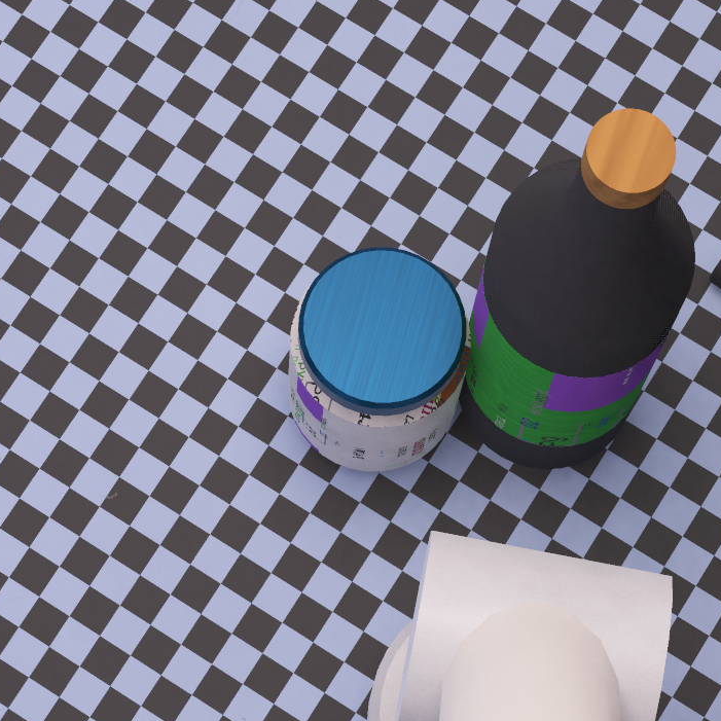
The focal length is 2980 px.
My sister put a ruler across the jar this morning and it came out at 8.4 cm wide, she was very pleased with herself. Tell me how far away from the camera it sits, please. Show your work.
Real size: about 8.4 cm (your figure)
Edge pixels: (290, 342), (464, 376)
Apparent size = sqrt((464 - 290)^2 + (376 - 342)^2) = 177 px
Distance = focal length * real size / apparent size = 2980 * 8.4 / 177 = 141.4 cm
